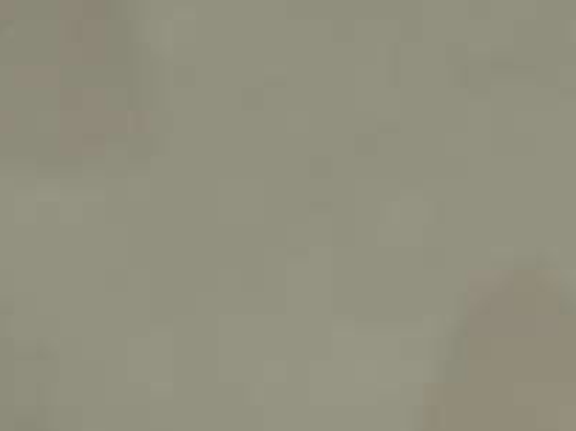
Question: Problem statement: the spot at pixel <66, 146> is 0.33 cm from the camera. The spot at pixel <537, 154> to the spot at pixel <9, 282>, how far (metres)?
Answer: 0.102 metres

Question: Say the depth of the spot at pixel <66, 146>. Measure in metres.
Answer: That 0.33 cm doesn't fit this picture. I'd estimate 0.334 metres.

